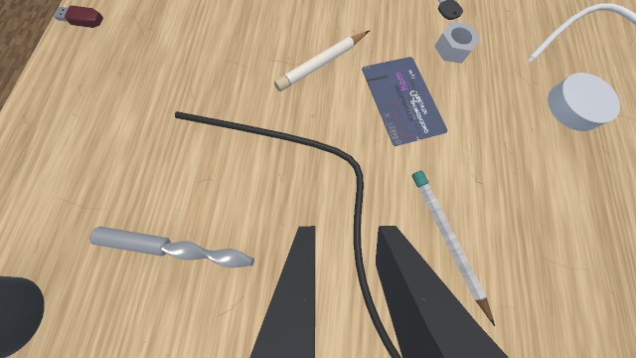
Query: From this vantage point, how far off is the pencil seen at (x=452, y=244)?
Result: 20.2 cm
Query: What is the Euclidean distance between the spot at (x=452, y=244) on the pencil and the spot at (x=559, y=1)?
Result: 31.8 cm
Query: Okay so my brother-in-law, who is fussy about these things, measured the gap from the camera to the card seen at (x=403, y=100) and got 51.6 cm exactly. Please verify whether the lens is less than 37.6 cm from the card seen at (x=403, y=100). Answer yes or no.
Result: No
